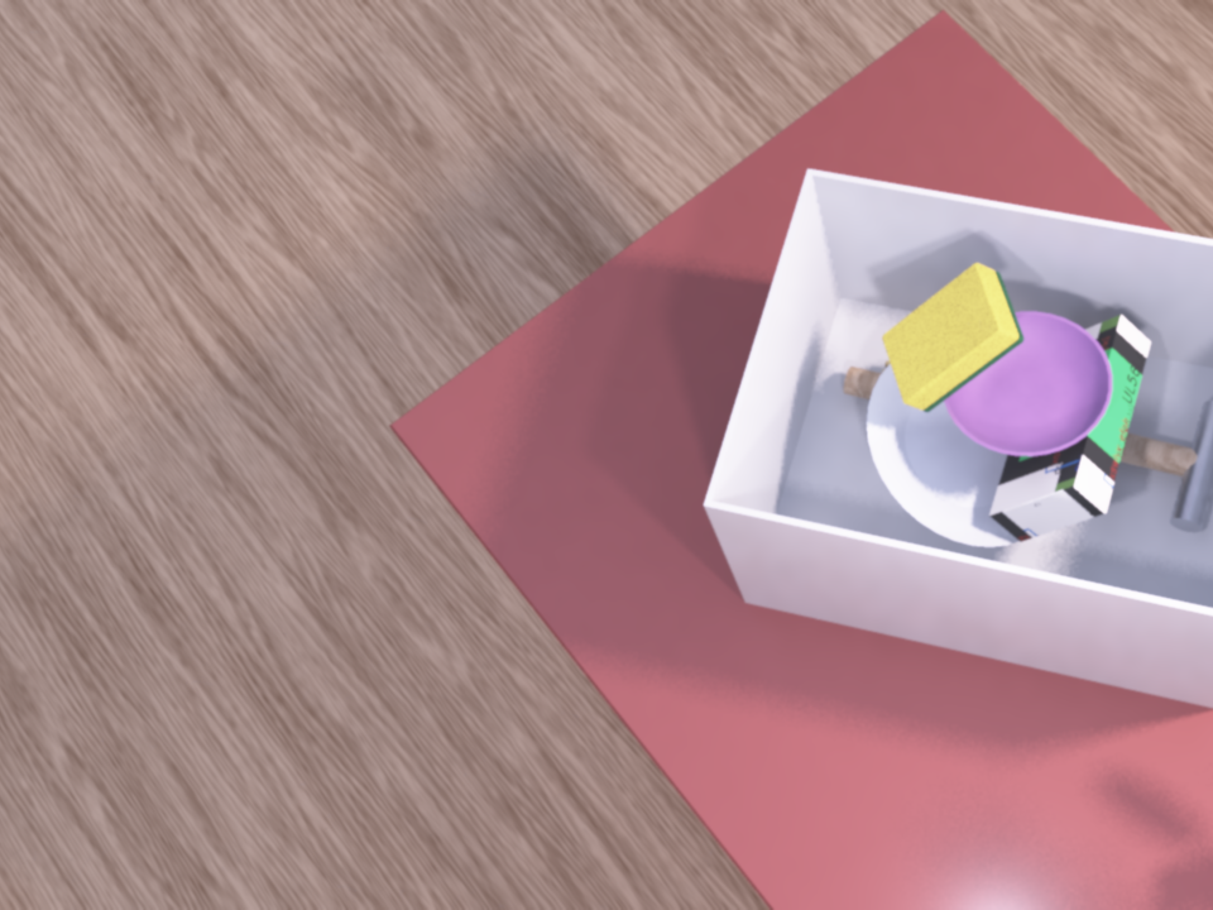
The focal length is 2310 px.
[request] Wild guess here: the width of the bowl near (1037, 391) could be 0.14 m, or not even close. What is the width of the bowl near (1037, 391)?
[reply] 0.13 m
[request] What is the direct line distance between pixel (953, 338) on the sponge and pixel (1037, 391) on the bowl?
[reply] 0.1 m
